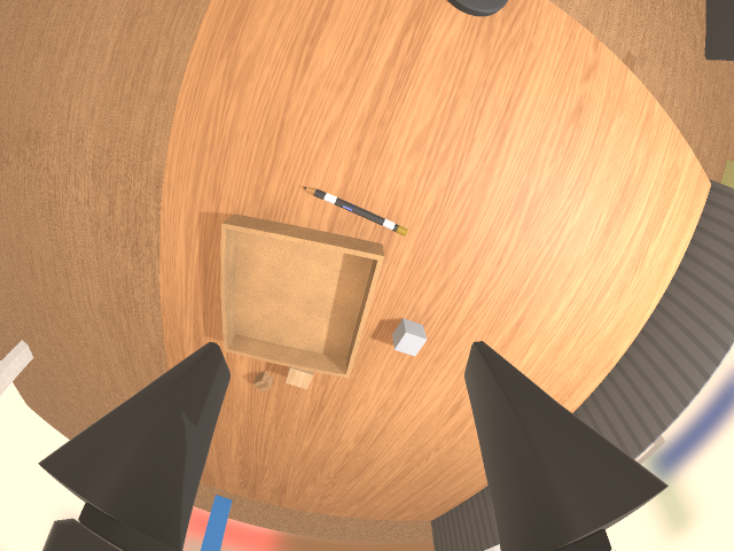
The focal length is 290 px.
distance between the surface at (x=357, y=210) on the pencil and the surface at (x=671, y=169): 617 mm
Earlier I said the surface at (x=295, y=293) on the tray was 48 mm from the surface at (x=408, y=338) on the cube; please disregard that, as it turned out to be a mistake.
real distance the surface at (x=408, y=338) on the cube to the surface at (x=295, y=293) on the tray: 181 mm
